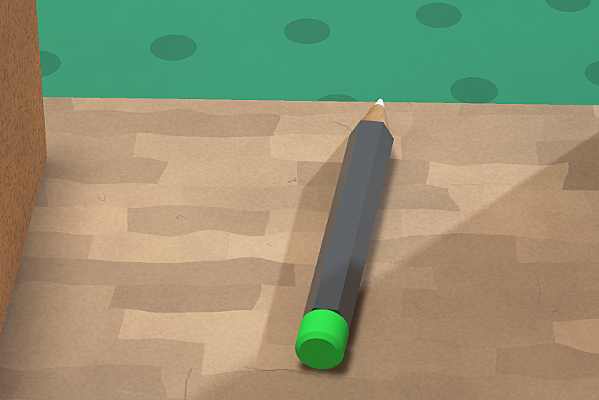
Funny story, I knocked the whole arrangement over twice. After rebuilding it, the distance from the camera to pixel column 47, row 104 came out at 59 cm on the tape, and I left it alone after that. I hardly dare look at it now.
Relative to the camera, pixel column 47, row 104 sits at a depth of 59 cm.
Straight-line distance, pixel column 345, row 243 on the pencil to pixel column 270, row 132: 5.3 cm.
